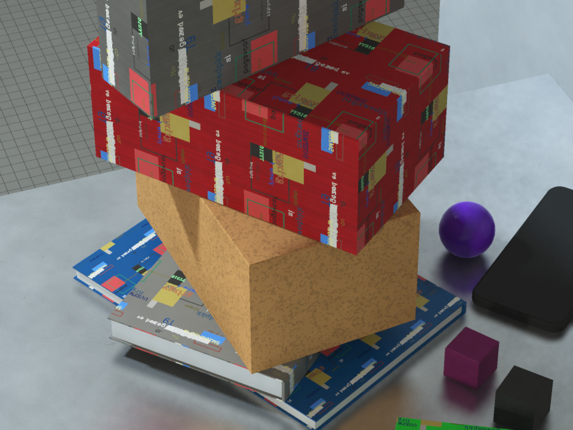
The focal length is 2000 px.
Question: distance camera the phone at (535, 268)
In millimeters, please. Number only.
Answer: 1390

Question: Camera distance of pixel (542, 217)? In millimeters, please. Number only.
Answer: 1434

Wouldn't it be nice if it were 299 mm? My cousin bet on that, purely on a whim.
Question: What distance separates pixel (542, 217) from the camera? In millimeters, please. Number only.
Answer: 1434

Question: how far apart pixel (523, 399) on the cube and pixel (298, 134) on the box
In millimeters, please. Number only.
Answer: 228

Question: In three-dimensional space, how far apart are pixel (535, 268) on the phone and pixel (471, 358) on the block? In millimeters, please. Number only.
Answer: 123

